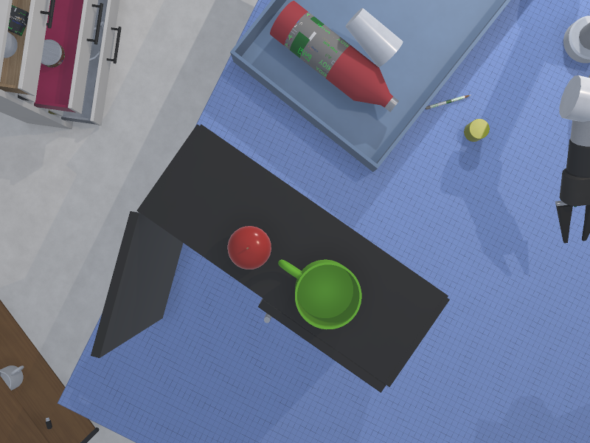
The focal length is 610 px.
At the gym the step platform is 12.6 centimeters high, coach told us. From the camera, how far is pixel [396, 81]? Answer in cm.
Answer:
136
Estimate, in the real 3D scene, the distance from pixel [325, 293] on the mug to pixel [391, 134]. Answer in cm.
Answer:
56.7
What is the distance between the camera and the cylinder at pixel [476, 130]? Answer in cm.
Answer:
131.7
